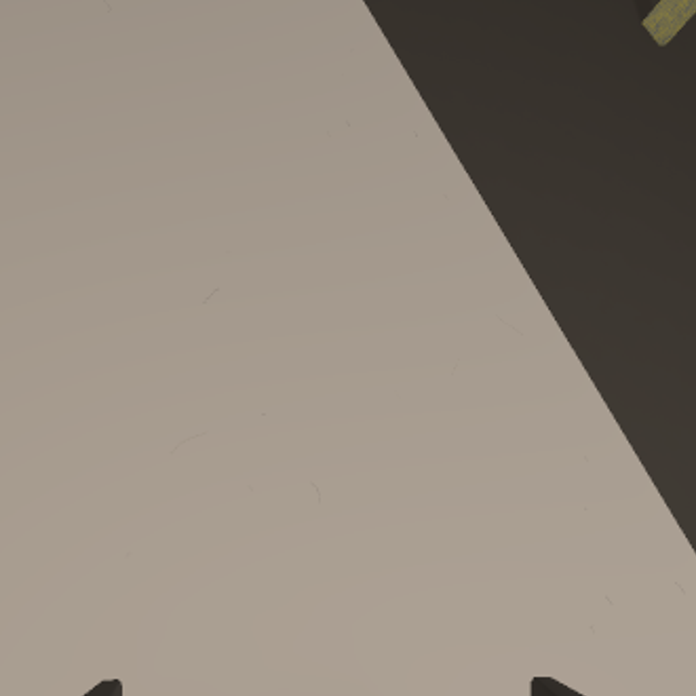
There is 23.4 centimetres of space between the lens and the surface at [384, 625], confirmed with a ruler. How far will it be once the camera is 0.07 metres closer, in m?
It works out to 0.164 metres.
